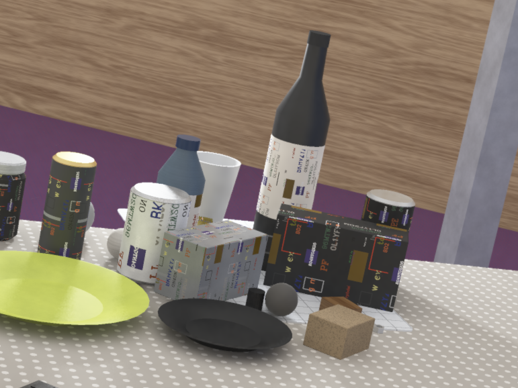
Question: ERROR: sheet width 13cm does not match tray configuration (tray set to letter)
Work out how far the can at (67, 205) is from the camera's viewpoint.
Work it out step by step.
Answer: Physical size ≈ 5.1 cm
Edge pixels: (45, 201), (88, 208)
Size in the image = √((88 - 45)² + (208 - 201)²) = 44 px
Focal length ≈ 1440 px
Distance from the camera = focal length × physical size / size in the image = 1440 × 5.1 / 44 = 166.9 cm
